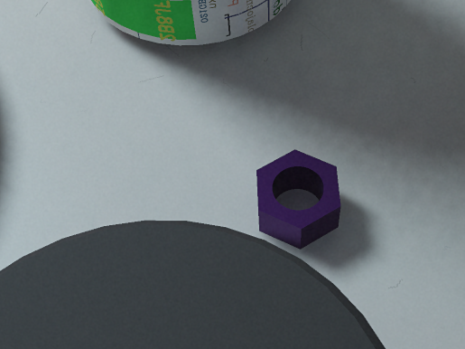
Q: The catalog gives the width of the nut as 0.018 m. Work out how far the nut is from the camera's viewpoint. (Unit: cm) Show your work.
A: Real span ≈ 1.8 cm (your figure)
Edges: (257, 201), (339, 197)
Span in pixels = √((339 - 257)² + (201 - 197)²) = 82 px
Focal length ≈ 760 px
Distance from the camera = focal length × real span / span in pixels = 760 × 1.8 / 82 = 16.7 cm
